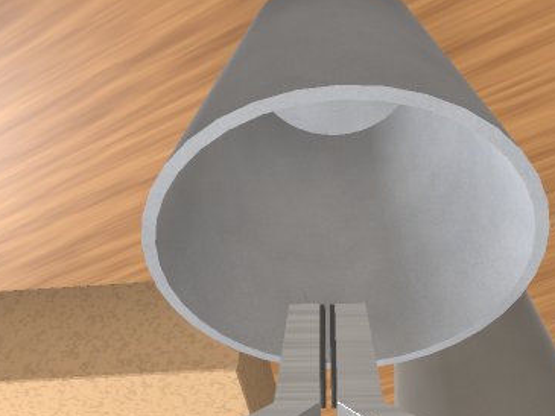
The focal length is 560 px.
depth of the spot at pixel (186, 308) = 14.2cm
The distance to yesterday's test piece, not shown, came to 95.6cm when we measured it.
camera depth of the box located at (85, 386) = 25.1cm
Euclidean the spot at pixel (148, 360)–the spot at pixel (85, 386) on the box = 2.9cm
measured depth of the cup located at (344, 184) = 19.6cm
